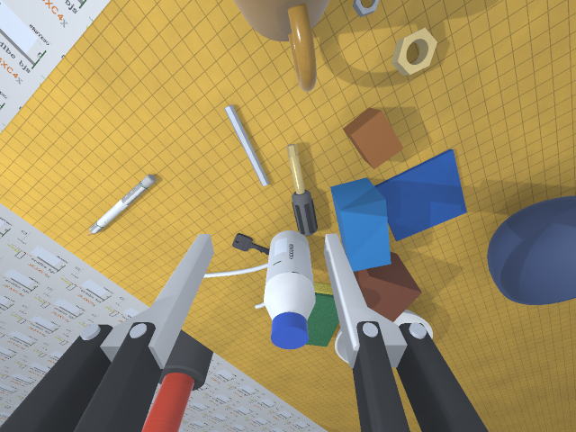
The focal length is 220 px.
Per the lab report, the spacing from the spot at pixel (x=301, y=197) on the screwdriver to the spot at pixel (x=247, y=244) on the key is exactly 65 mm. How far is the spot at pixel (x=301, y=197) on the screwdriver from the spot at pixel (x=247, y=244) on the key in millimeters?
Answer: 65 mm
